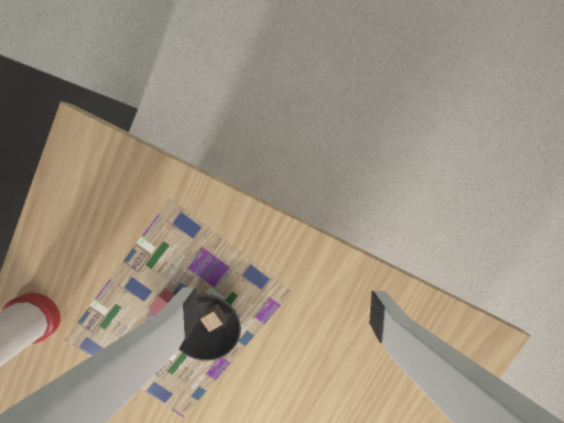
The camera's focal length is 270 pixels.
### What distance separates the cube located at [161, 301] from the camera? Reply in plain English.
It's about 18.1 inches away.

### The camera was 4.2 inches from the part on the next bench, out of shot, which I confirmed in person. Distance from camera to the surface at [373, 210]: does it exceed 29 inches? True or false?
true

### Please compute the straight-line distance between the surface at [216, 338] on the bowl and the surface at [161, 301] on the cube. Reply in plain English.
Approximately 4.8 inches.

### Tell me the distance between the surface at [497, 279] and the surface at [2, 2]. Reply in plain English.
Just about 87.5 inches.

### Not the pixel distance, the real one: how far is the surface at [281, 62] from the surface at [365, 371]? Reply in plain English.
I get 40.1 inches.

